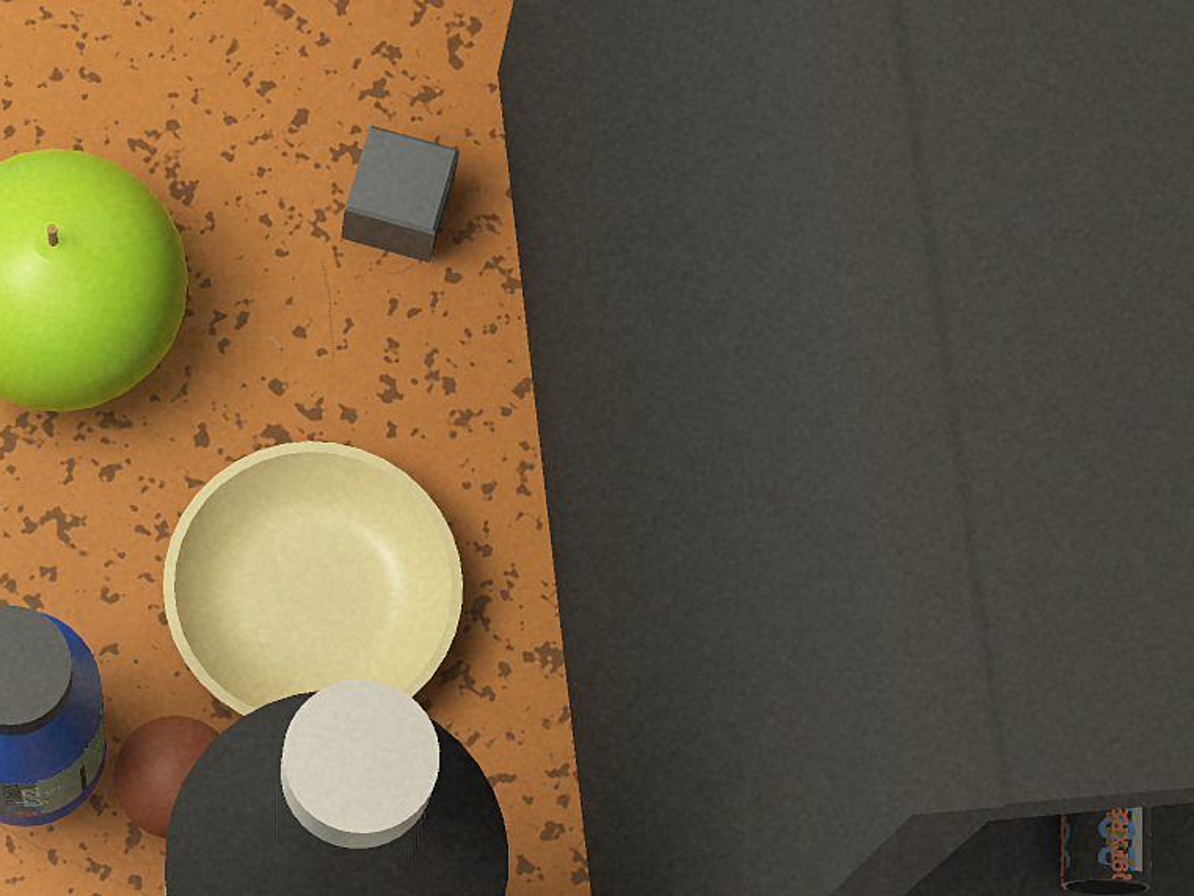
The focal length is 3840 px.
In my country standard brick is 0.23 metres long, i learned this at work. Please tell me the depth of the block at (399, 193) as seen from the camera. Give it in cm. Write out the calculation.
True size ≈ 2.6 cm
Endpoints: (353, 180), (445, 206)
Size in pixels = √((445 − 353)² + (206 − 180)²) = 96 px
Depth = focal length × true size ÷ size in pixels = 3840 × 2.6 ÷ 96 = 104.0 cm
